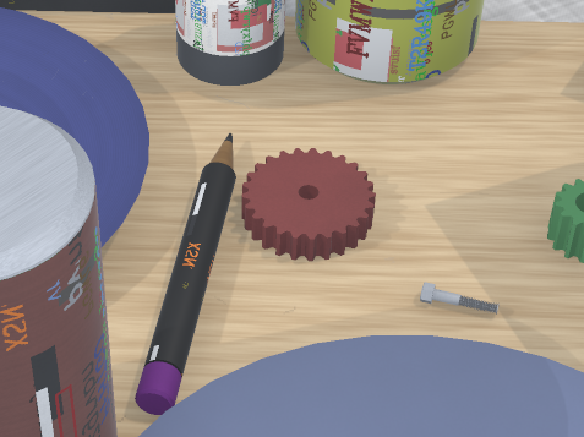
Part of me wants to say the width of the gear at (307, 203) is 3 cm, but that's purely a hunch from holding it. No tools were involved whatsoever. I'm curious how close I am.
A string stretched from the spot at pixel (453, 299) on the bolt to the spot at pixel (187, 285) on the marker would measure 9 cm.
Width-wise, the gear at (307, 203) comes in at 5 cm.
